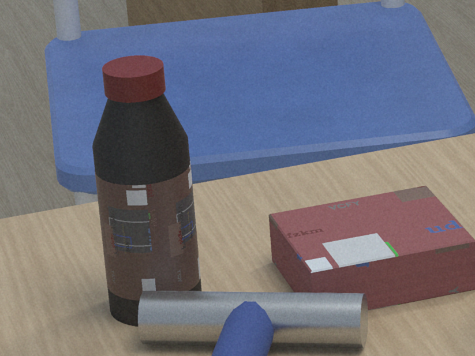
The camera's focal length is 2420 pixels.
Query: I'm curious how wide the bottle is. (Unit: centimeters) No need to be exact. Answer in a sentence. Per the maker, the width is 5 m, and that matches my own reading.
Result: I think there's been a mix-up: it looks like 5 cm, not 5 m.
